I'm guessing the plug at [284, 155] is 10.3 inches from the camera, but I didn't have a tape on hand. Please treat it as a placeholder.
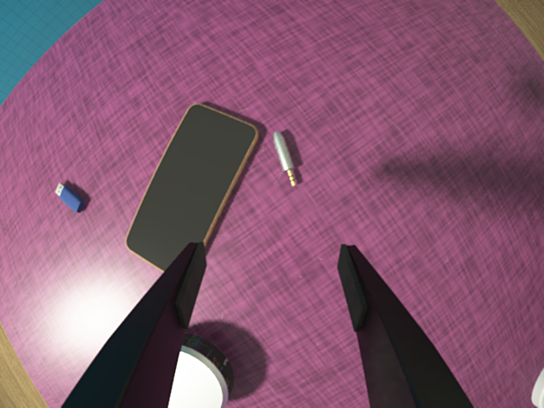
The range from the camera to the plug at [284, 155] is 8.8 inches.
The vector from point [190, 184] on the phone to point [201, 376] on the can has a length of 6.3 inches.
